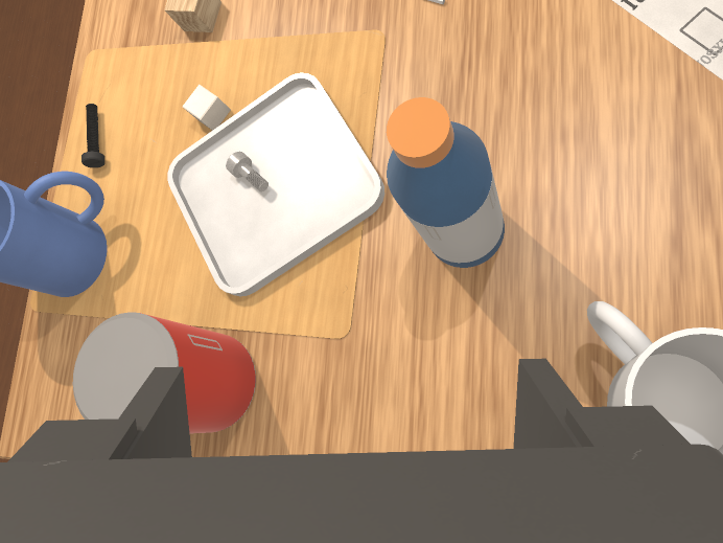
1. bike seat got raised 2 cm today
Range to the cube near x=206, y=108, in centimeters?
Its depth is about 49.8 cm.
